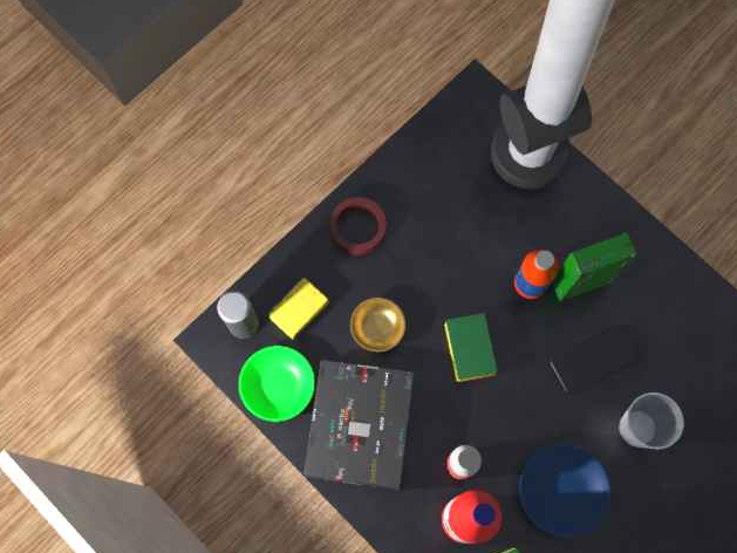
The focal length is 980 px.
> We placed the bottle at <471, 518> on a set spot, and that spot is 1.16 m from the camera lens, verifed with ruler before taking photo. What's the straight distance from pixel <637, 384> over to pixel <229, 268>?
1.11 m
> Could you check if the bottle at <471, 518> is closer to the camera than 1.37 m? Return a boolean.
True
